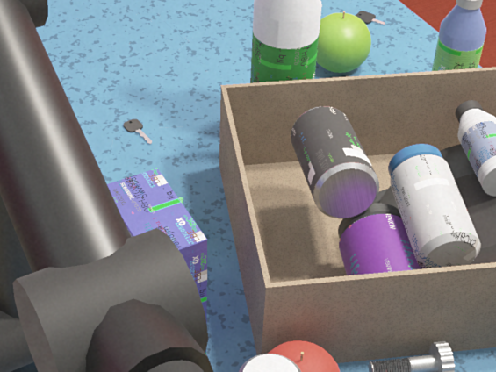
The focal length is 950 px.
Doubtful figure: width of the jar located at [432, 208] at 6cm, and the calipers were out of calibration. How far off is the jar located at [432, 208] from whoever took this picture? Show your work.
True size ≈ 5.9 cm
Opposite edges: (402, 218), (461, 197)
Apparent size = √((461 - 402)² + (218 - 197)²) = 63 px
Depth = focal length × true size / apparent size = 950 × 5.9 / 63 = 89.0 cm
